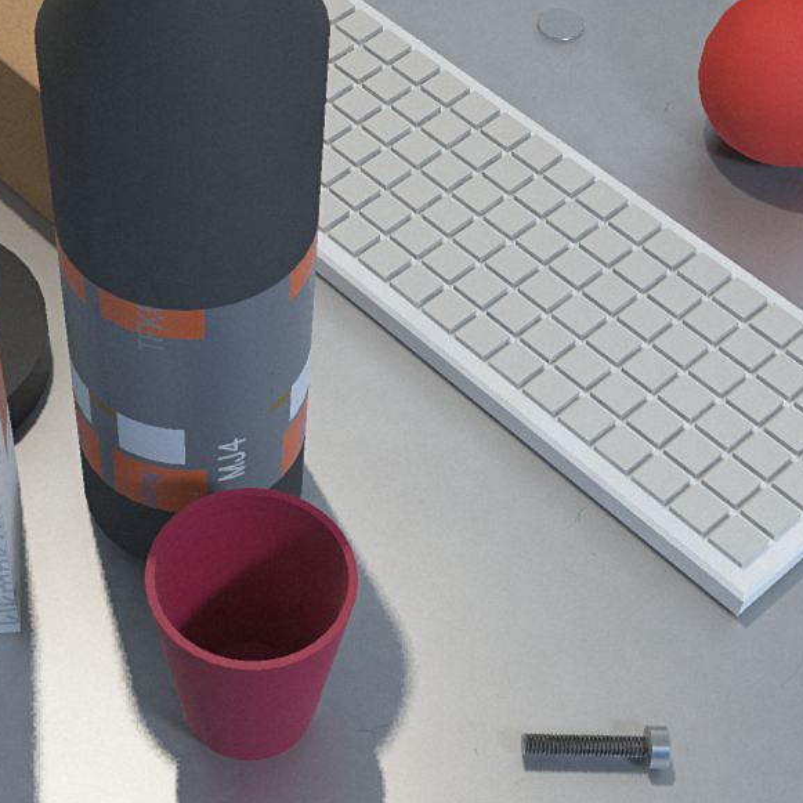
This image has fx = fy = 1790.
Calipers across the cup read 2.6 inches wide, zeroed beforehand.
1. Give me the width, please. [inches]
2.6 inches
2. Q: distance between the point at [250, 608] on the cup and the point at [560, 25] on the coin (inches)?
Straight line: 14.7 inches.
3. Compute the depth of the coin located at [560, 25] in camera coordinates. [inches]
34.1 inches from the camera.
